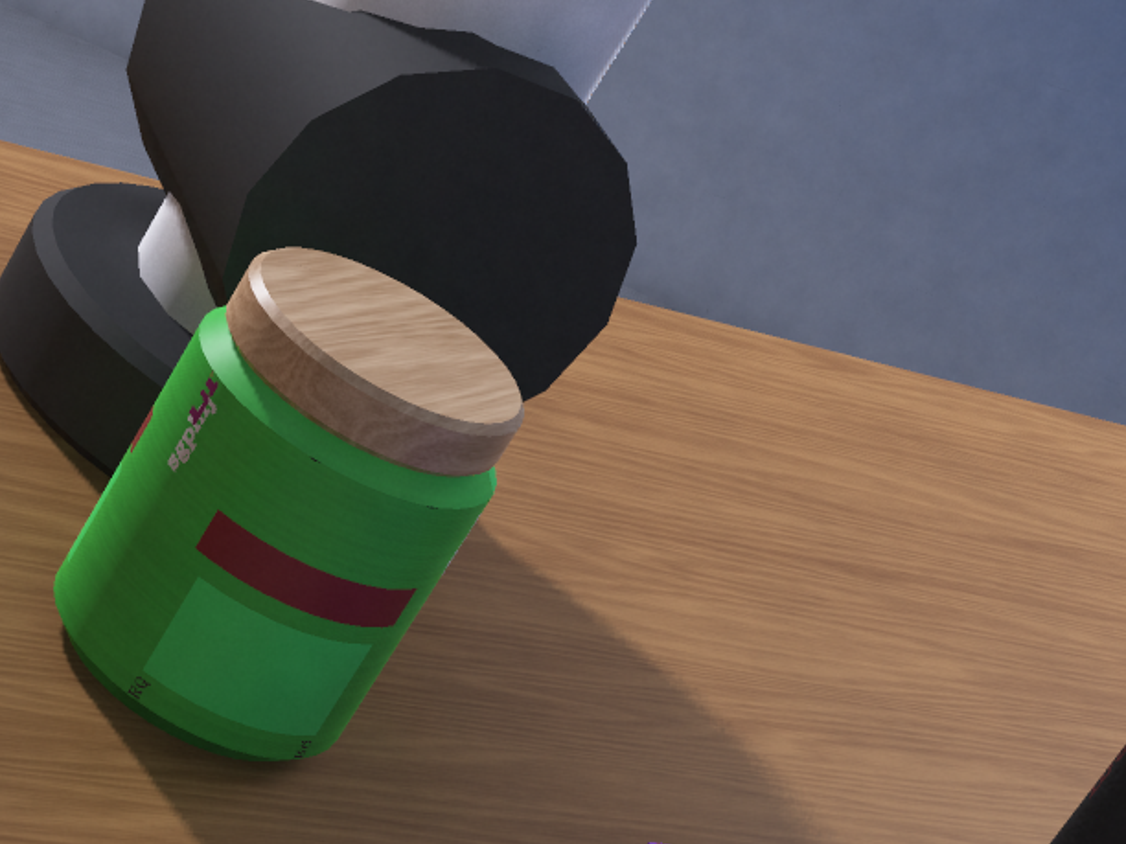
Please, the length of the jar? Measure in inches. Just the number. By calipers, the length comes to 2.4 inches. 2.4
